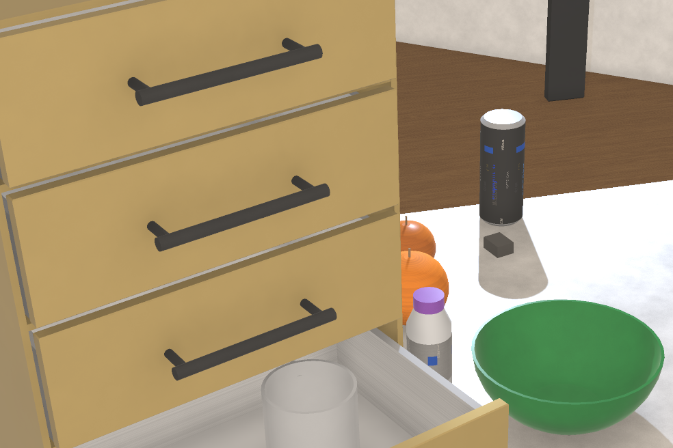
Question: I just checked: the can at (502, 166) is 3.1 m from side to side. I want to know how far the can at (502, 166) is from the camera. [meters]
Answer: about 1.58 m

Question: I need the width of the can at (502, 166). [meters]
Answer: About 0.05 m, going by the photo. Is 3.1 m a typo?

